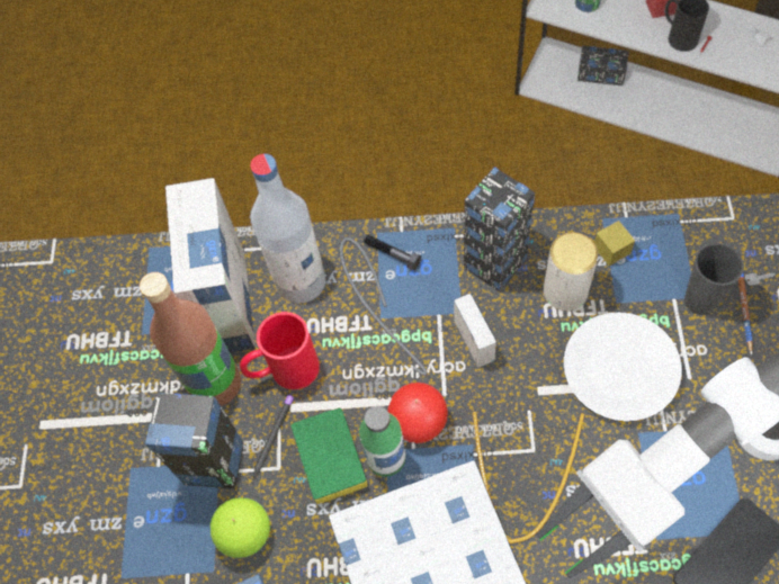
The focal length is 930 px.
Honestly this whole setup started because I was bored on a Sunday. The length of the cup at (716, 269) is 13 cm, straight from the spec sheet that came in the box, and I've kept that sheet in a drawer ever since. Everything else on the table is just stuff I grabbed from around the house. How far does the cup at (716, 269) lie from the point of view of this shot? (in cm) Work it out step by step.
Actual span: about 13.0 cm, as given
Edge pixels: (685, 305), (732, 248)
Apparent span = sqrt((732 - 685)^2 + (305 - 248)^2) = 74 px
Depth = focal length * actual span / apparent span = 930 * 13.0 / 74 = 163.4 cm
